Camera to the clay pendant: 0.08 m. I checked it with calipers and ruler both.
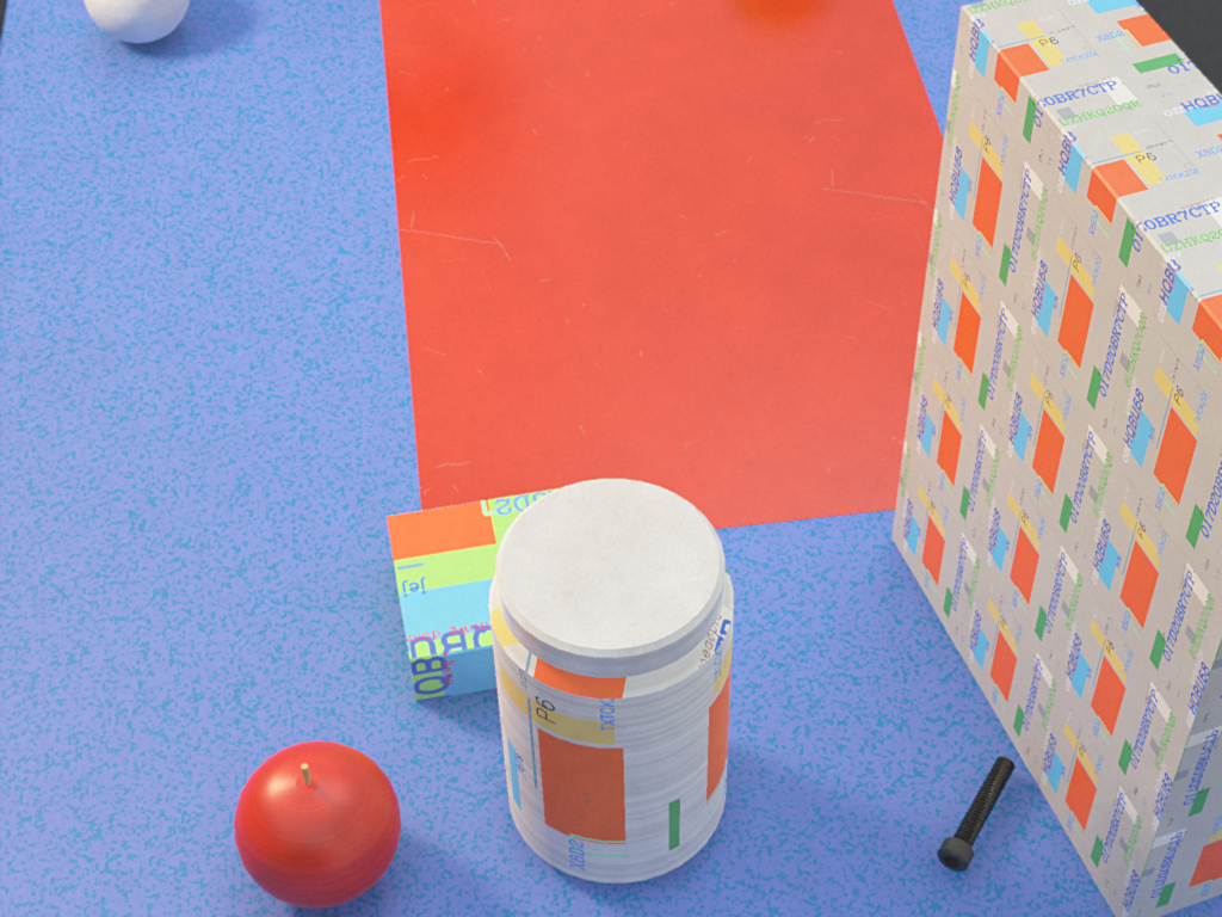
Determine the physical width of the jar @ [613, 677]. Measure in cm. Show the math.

Depth ≈ 69.8 cm
Endpoints: (497, 681), (729, 681)
Span in pixels = 729 − 497 = 232 px
Focal length ≈ 2040 px
Physical span = depth × span in pixels / focal length = 69.8 × 232 / 2040 = 7.9 cm
